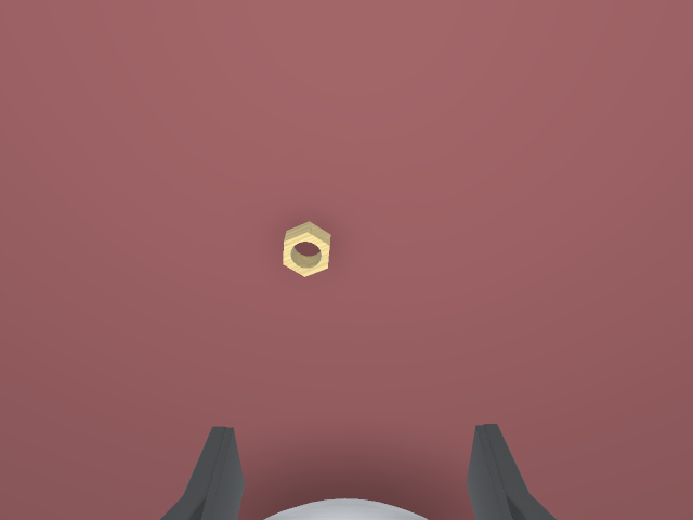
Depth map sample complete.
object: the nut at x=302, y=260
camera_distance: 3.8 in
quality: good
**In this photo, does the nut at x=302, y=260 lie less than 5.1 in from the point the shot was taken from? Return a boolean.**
True

